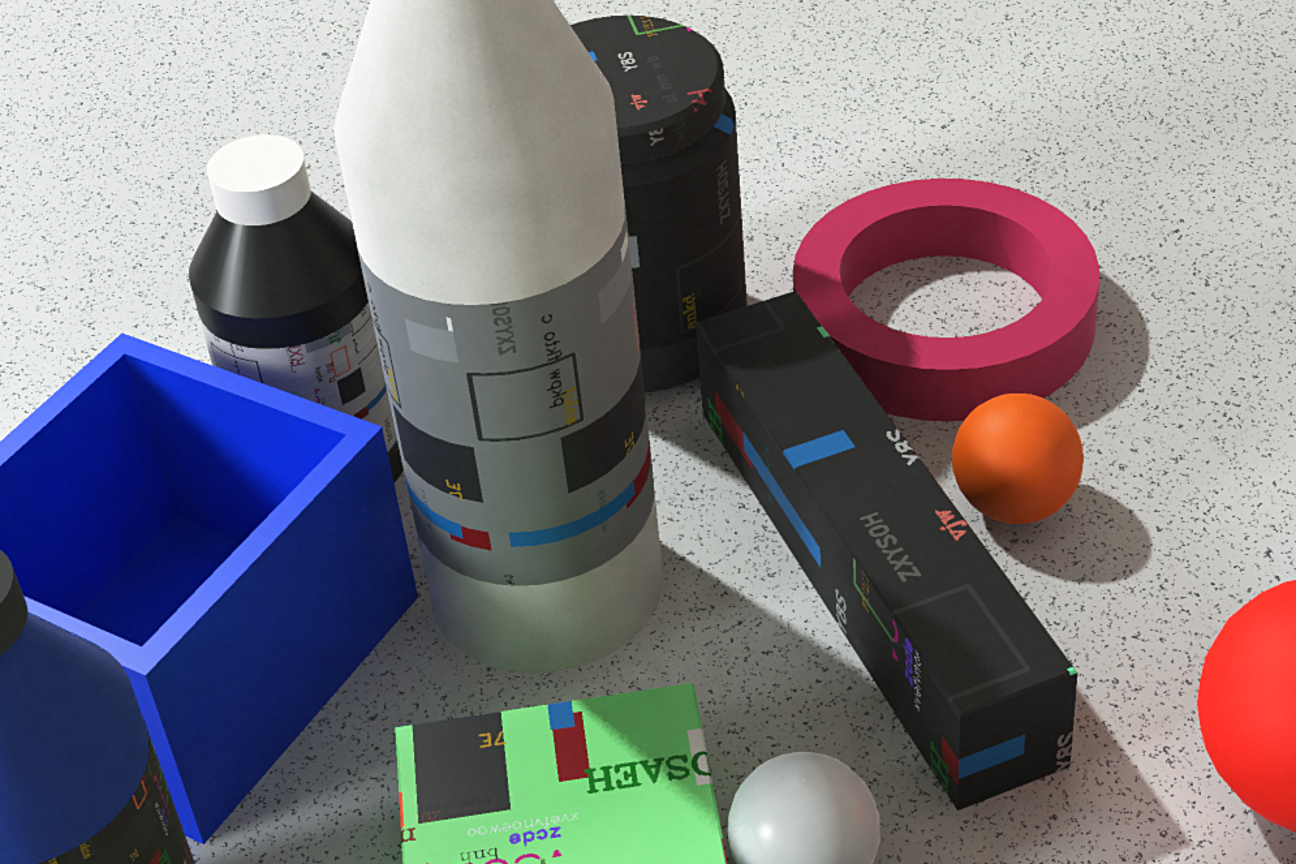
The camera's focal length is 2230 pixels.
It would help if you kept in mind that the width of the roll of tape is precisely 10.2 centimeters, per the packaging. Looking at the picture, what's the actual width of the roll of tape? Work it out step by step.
Real size = 10.2 cm, as given
There's nothing to calculate: the width is 10.2 cm.
